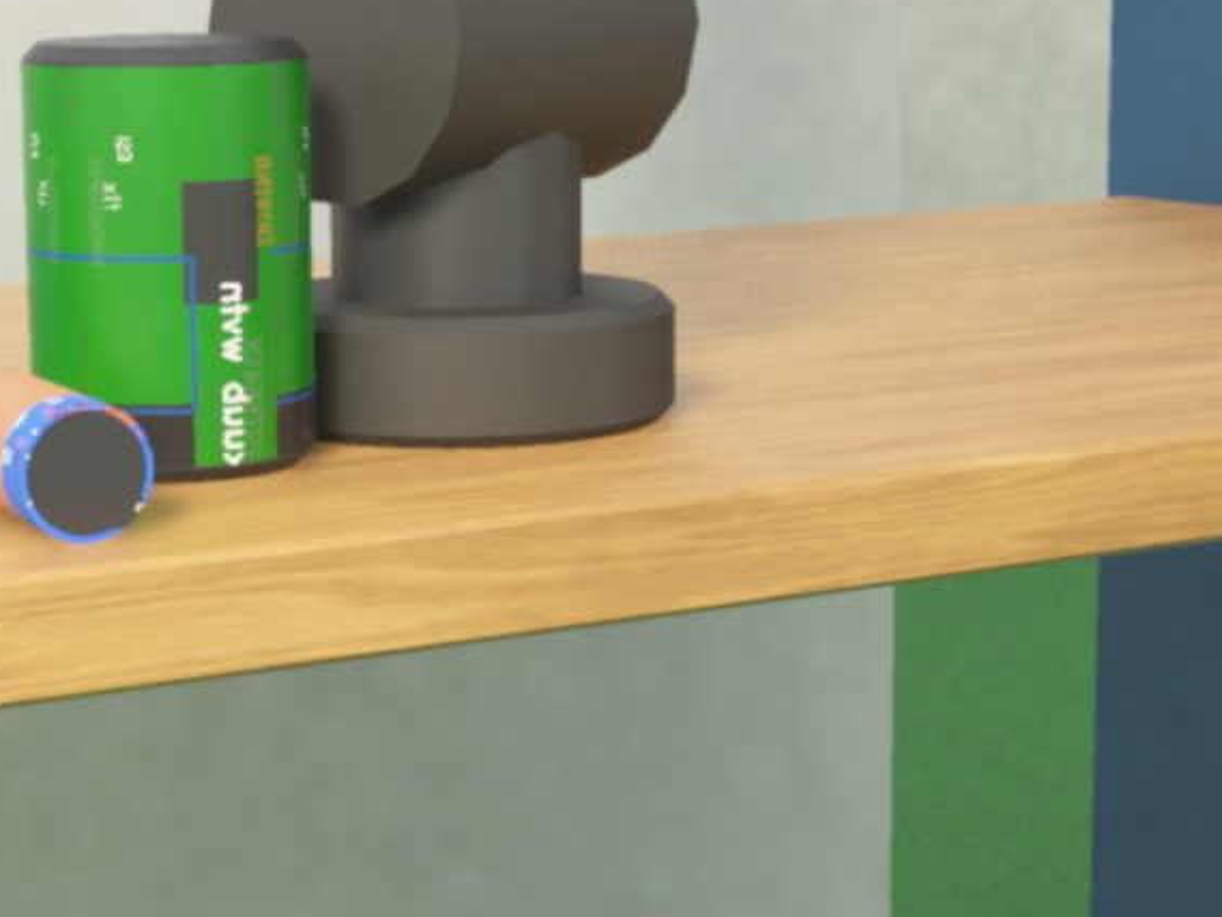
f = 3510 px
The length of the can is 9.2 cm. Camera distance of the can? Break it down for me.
True size ~ 9.2 cm, as given
Opposite edges: (163, 35), (172, 482)
Size in pixels = sqrt((172 - 163)**2 + (482 - 35)**2) = 447 px
Distance = focal length * true size / size in pixels = 3510 * 9.2 / 447 = 72.2 cm
